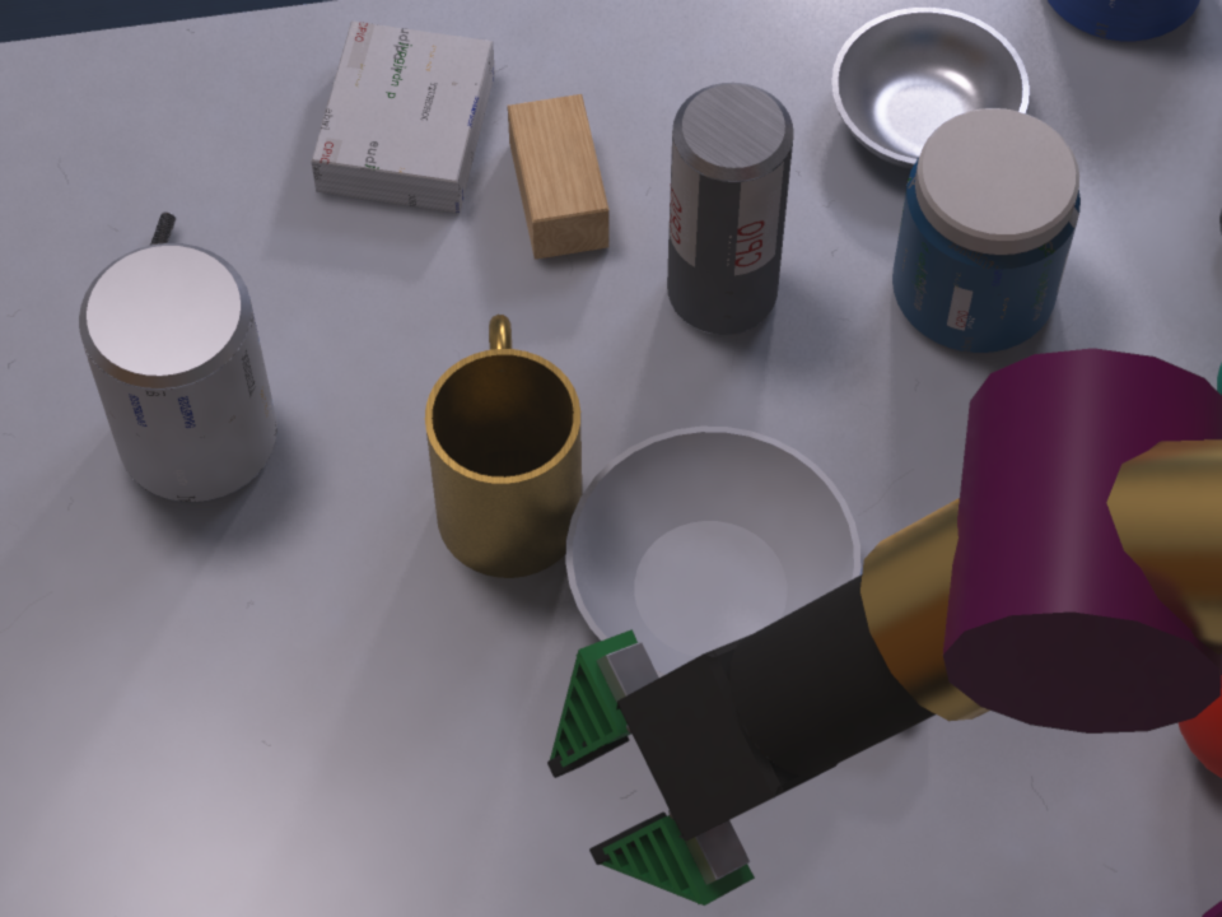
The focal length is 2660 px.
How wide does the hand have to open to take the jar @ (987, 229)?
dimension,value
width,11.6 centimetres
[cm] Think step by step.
True size = 11.6 cm (as stated)
Answer: 11.6 cm
